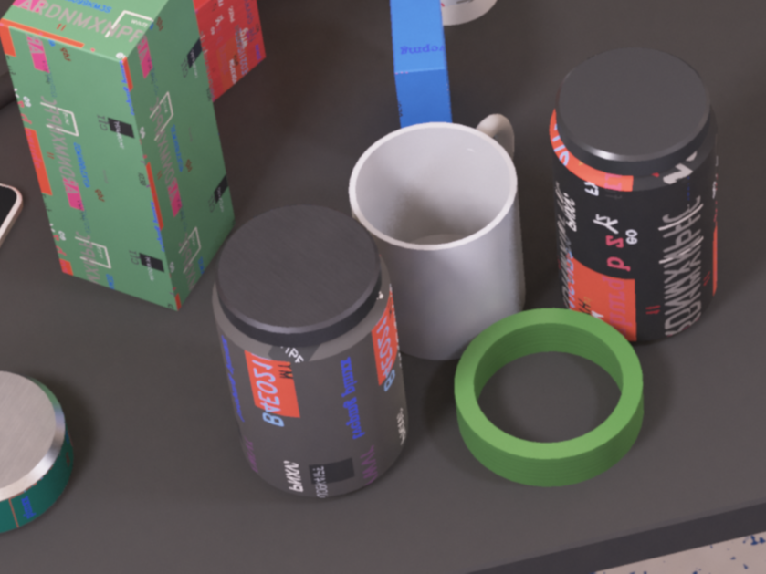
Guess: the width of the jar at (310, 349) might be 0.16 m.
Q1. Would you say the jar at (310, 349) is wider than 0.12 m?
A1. No.

